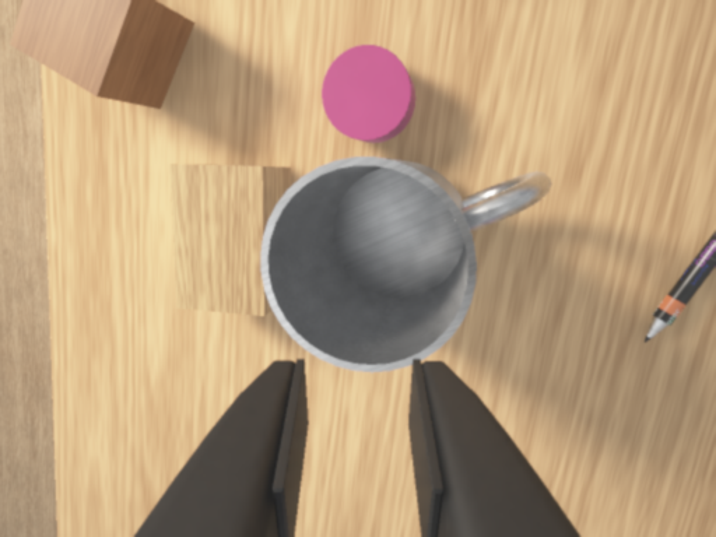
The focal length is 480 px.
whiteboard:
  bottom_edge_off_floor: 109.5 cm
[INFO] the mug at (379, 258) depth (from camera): 28.1 cm.
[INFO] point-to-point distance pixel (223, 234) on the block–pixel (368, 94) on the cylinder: 10.4 cm.
